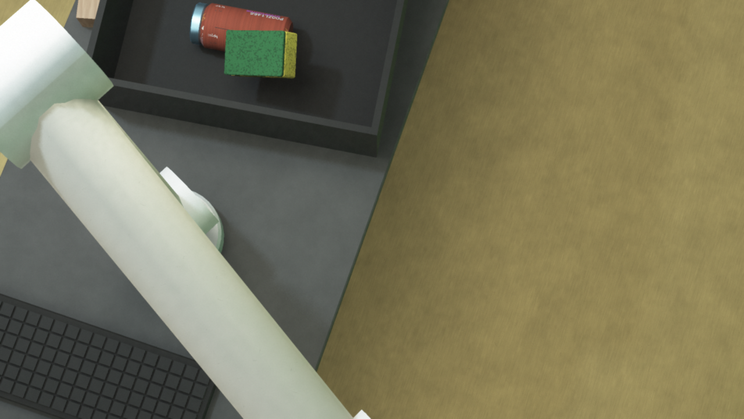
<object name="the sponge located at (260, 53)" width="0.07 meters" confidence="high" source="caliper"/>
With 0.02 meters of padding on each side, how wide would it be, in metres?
0.11 meters
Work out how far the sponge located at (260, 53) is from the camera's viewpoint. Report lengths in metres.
Roughly 1.69 meters
